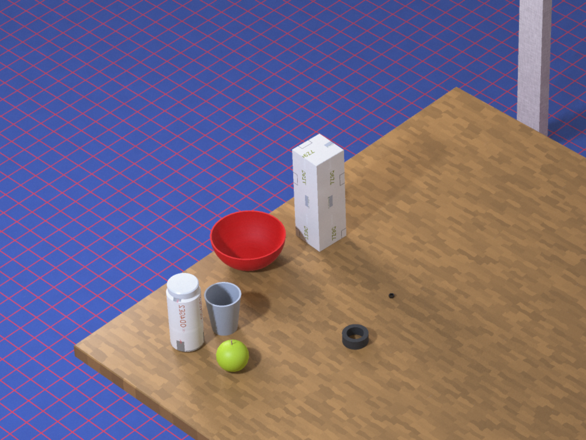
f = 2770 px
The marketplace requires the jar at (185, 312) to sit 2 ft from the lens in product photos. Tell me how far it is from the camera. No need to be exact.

approx. 16 ft

